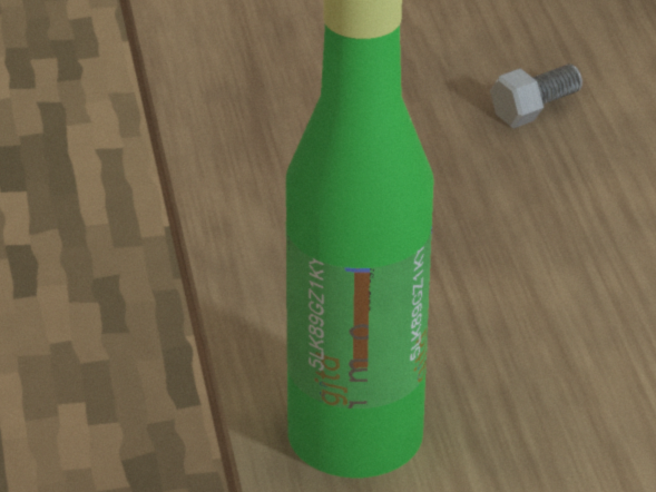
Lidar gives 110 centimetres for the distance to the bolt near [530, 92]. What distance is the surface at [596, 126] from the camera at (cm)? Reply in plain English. 111.2 centimetres.
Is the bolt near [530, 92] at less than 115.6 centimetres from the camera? yes
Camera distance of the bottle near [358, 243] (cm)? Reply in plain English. 83.9 centimetres from the camera.
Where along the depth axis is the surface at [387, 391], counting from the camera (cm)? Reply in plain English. Depth: 88.7 centimetres.
